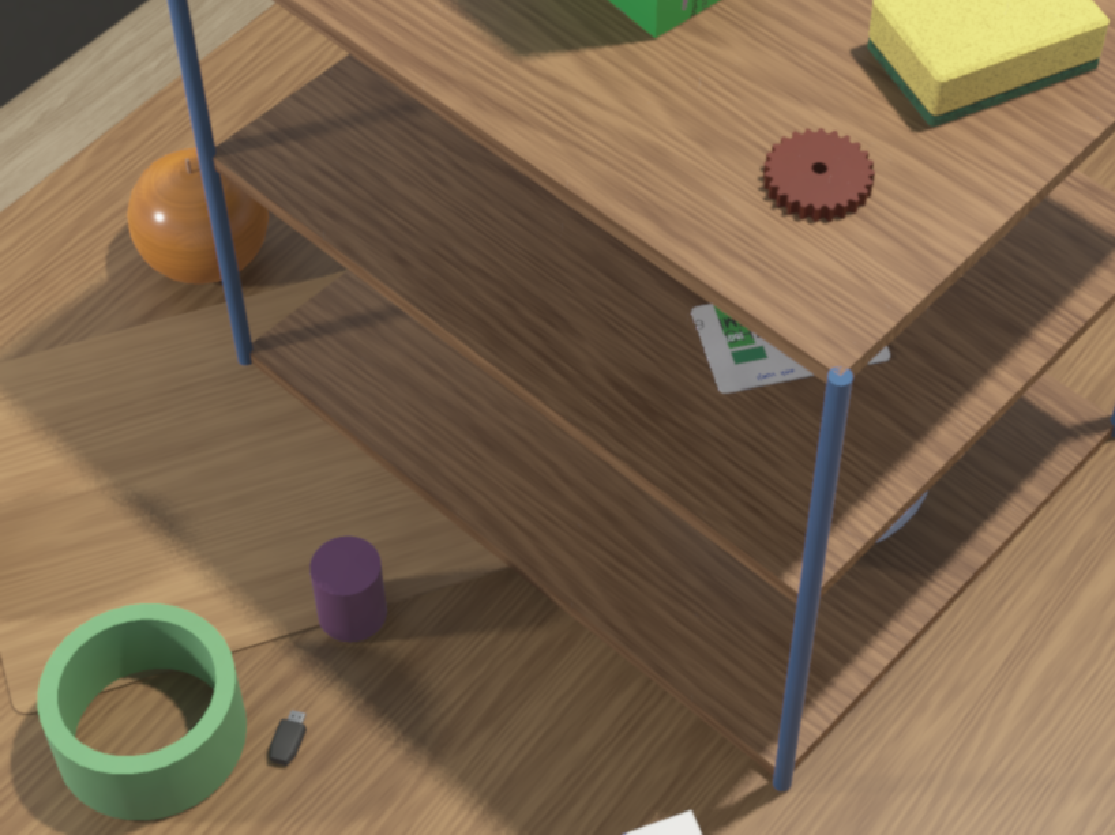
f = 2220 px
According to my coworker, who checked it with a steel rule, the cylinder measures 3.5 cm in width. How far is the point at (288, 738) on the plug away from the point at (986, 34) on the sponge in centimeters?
Straight-line distance, the point at (288, 738) on the plug to the point at (986, 34) on the sponge: 49 cm.
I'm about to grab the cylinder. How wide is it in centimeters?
Edge to edge, the cylinder spans 3.5 cm.
